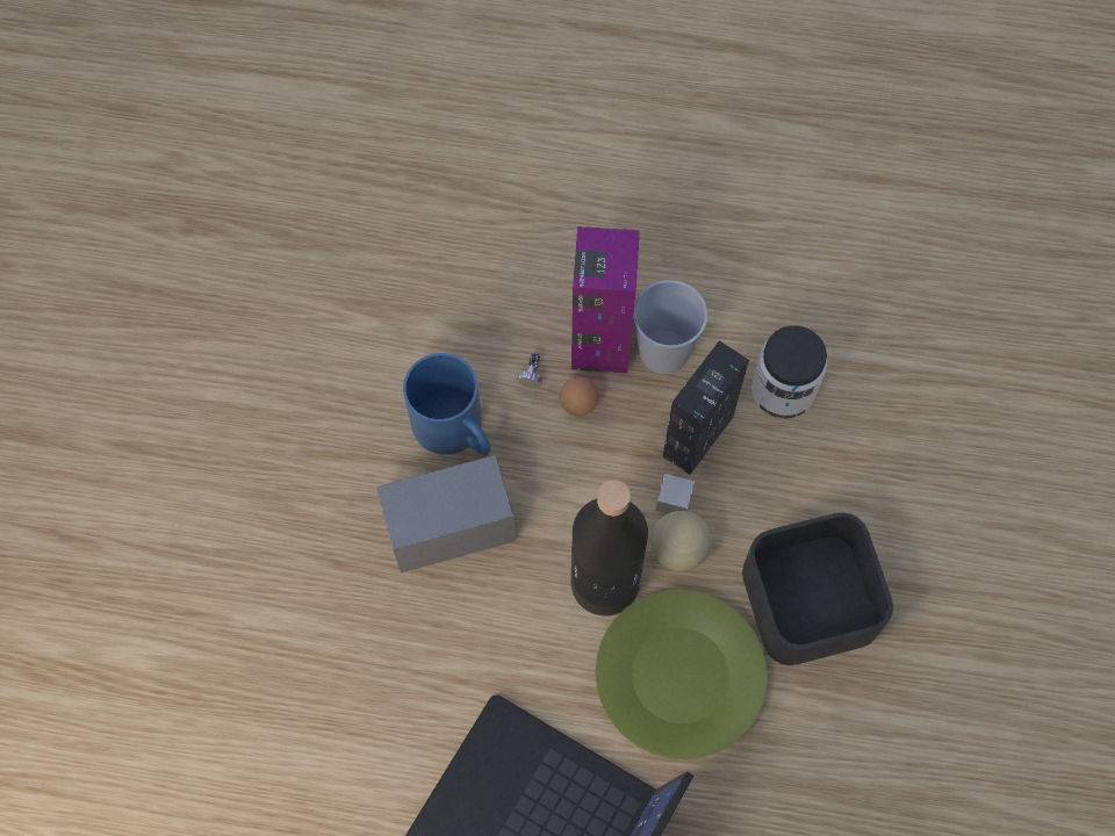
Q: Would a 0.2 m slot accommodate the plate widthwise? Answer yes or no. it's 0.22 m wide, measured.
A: no
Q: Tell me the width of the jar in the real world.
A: 0.09 m
